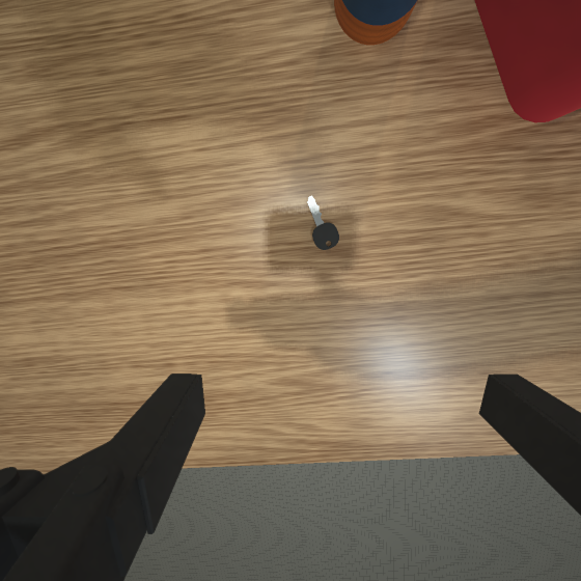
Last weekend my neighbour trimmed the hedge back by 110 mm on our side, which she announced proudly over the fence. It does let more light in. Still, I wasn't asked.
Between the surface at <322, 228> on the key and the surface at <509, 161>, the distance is 129 mm.
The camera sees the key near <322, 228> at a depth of 176 mm.
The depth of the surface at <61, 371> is 215 mm.
